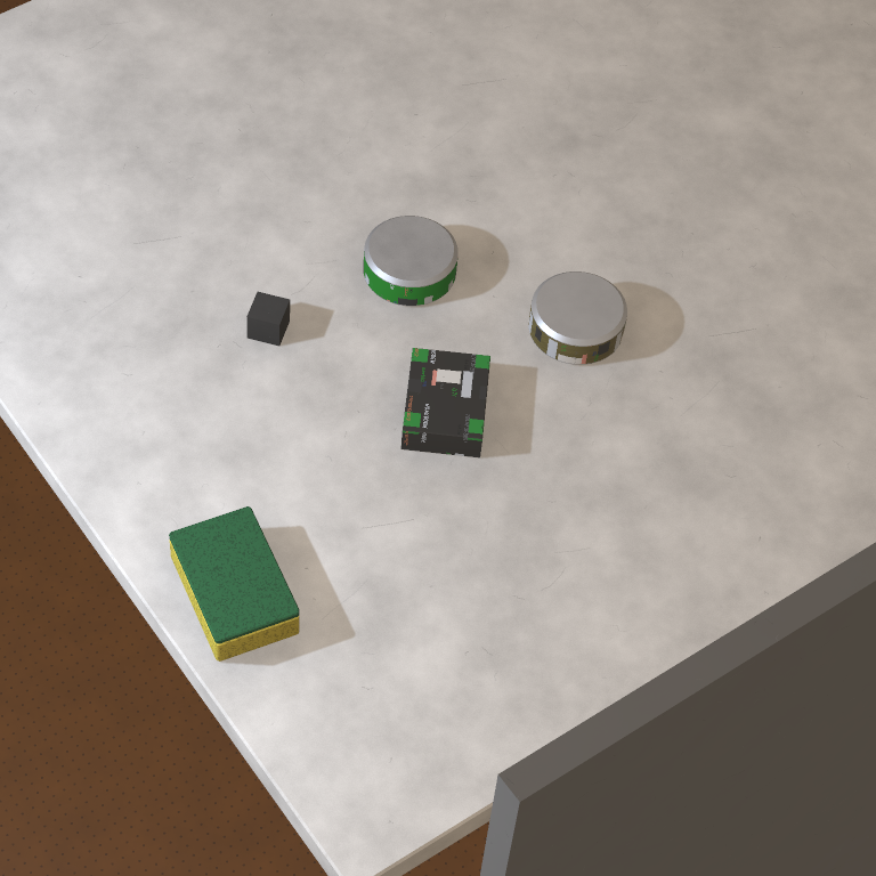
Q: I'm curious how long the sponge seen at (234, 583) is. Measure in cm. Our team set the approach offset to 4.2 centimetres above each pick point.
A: 12
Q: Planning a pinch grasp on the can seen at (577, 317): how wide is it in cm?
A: 8
